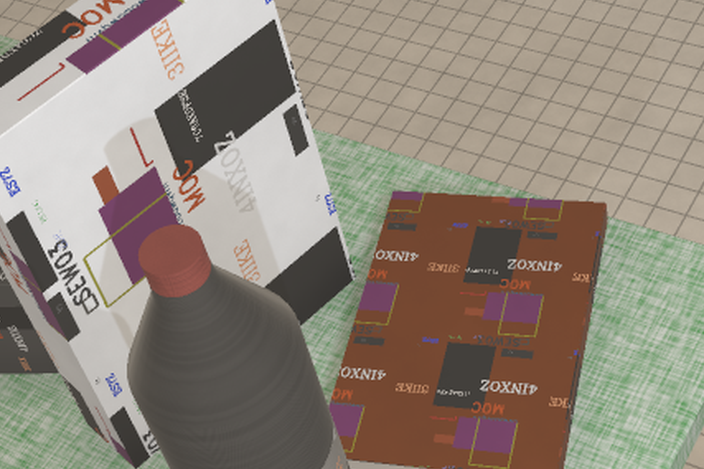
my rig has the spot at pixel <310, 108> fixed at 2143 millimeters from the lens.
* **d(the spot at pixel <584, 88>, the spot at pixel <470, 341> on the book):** 1118 millimeters
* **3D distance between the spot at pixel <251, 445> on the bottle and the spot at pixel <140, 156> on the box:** 207 millimeters
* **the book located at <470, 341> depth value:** 1006 millimeters
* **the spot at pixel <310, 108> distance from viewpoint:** 2143 millimeters
